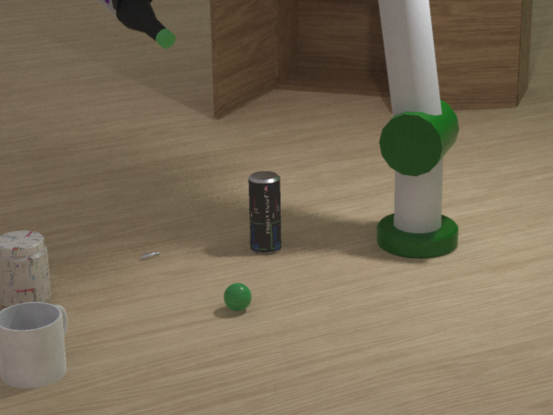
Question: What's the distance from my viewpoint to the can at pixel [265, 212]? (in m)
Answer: 2

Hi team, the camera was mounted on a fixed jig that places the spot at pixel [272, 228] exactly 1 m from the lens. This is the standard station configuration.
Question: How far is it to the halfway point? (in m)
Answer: 0.5

